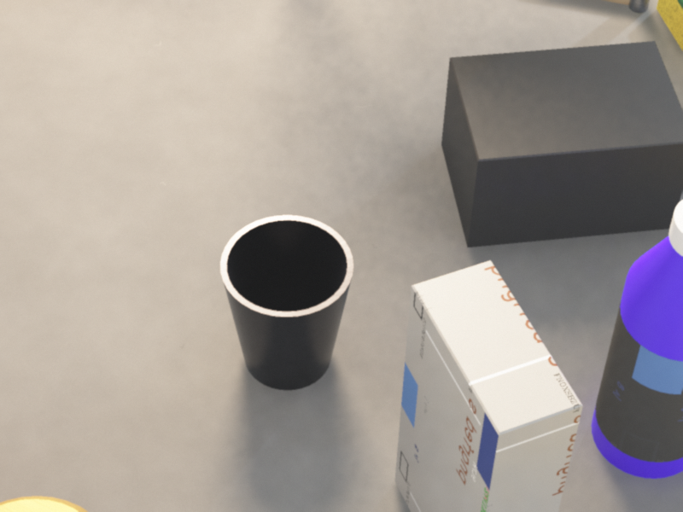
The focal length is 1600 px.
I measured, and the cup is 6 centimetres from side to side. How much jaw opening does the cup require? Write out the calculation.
True size ≈ 6.0 cm (from the question)
So the width is 6.0 cm.
